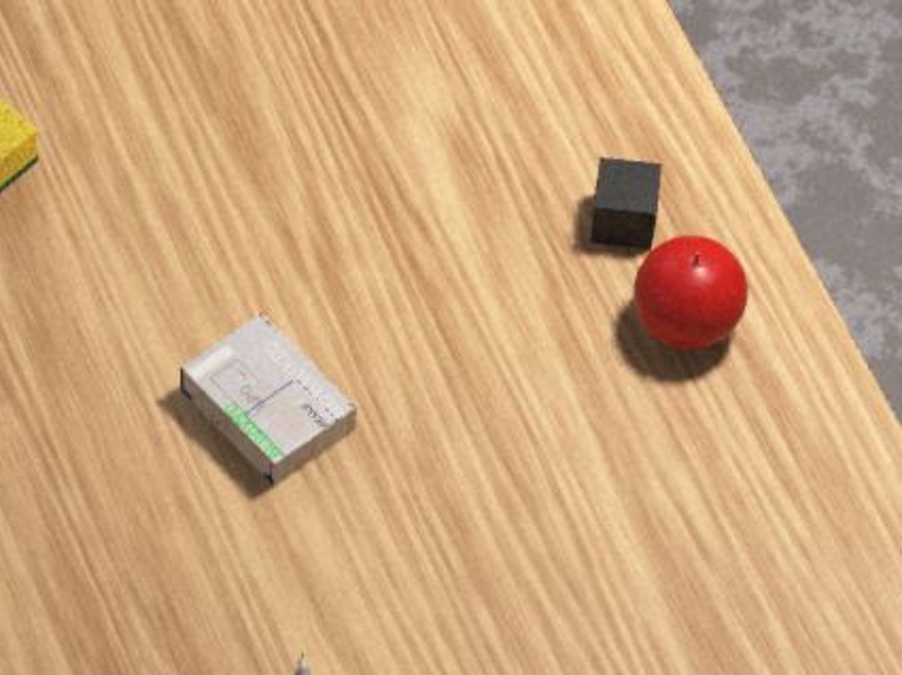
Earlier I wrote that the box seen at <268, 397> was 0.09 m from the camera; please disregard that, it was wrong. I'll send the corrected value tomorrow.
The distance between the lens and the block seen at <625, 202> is 2.69 m.
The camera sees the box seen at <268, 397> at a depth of 2.63 m.
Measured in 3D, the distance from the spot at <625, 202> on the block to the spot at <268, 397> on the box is 0.28 m.
